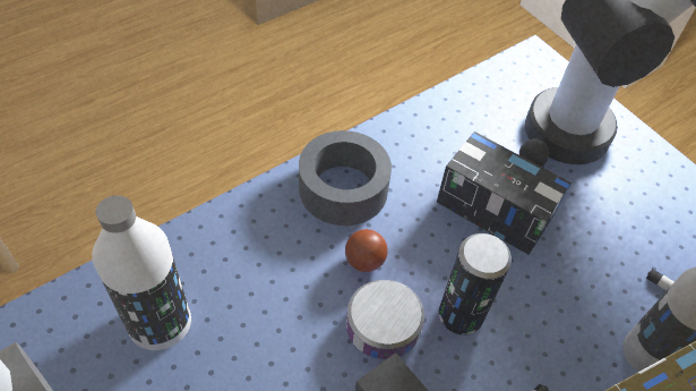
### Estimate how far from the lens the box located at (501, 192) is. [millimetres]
793 mm

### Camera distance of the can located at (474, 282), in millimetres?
669 mm

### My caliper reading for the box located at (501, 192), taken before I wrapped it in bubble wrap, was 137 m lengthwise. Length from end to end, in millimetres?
137 m can't be right. It looks like about 137 mm.

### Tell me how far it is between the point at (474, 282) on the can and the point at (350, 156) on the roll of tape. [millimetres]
284 mm

